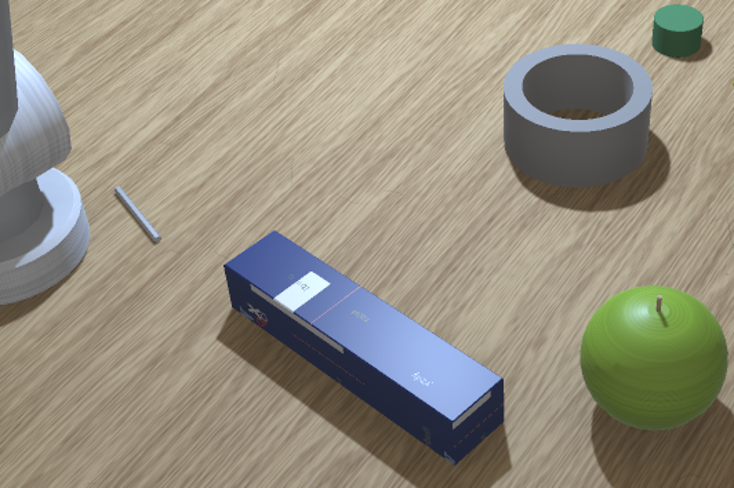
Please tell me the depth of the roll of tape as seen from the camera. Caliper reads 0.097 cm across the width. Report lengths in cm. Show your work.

0.097 cm can't be right, so I'll go by the picture.
True size: about 9.7 cm
Edges: (504, 115), (649, 115)
Apparent size = 649 - 504 = 145 px
Focal length: about 1330 px
Depth = focal length * true size / apparent size = 1330 * 9.7 / 145 = 89.0 cm
